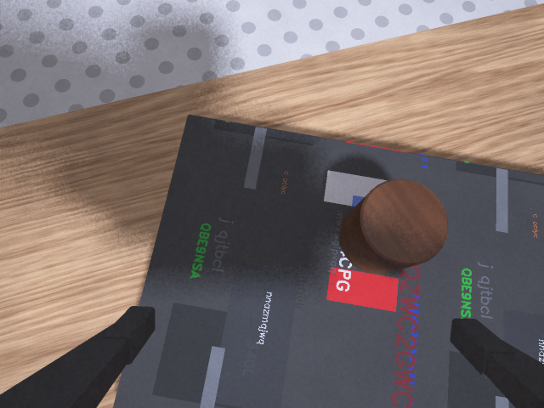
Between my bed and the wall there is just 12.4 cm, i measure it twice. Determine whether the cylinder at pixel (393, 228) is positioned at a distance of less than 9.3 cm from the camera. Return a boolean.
false

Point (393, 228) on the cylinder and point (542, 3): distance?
Just about 23 cm.

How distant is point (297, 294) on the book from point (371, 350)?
I get 3.8 cm.

